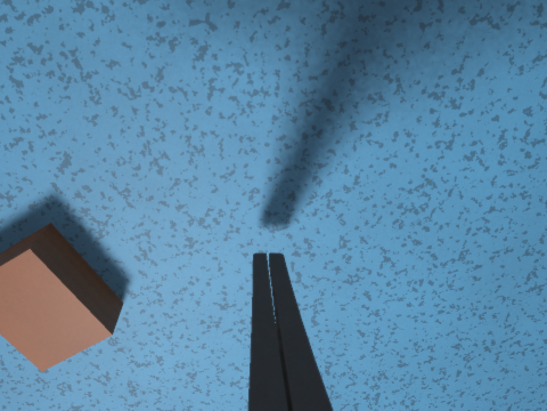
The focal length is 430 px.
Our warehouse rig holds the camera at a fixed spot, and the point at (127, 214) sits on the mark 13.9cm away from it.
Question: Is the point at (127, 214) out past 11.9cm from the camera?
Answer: yes

